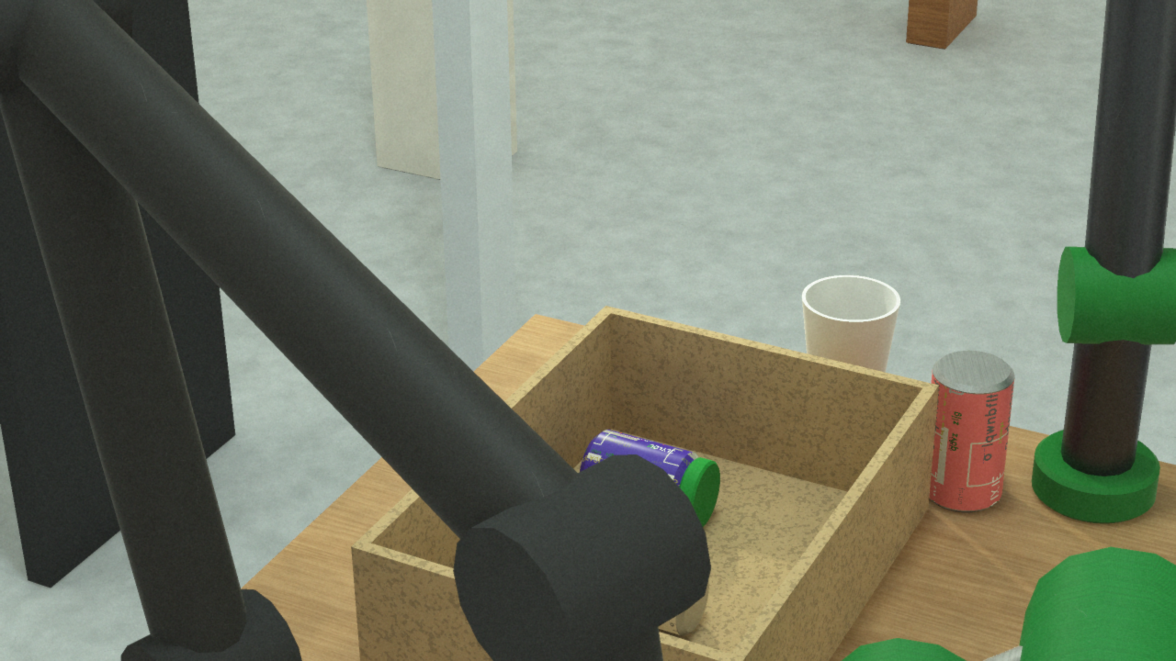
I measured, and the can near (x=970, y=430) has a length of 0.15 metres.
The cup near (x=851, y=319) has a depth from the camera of 2.07 metres.
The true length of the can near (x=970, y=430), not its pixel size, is 0.15 metres.
